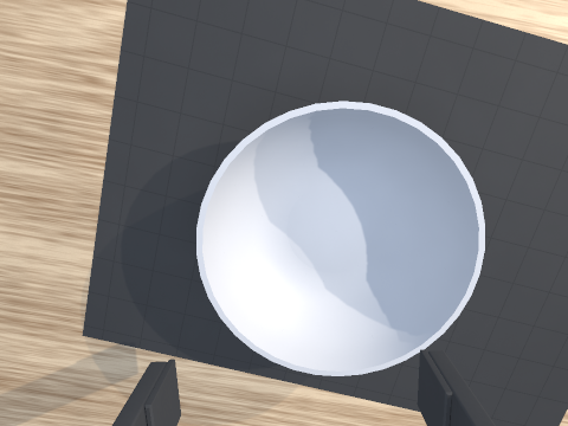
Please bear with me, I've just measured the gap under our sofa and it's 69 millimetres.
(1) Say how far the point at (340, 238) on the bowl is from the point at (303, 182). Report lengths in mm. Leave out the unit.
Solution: 39
